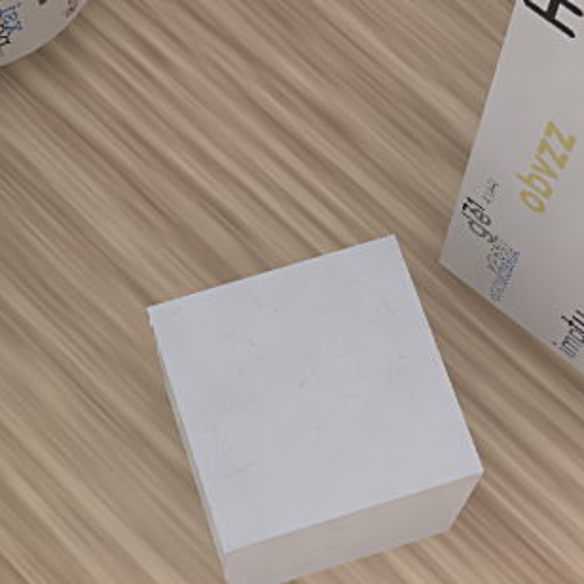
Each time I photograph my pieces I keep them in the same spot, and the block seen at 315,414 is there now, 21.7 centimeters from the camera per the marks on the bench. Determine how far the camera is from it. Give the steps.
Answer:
Distance from the camera ≈ 21.7 cm (from the question)
So the depth is 21.7 cm.
